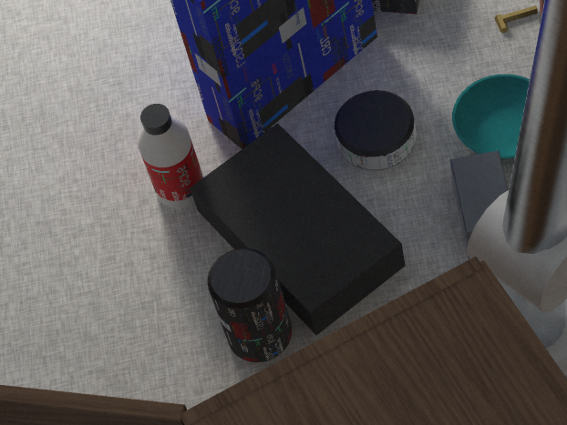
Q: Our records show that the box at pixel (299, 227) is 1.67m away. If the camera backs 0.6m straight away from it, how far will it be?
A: 2.27m.
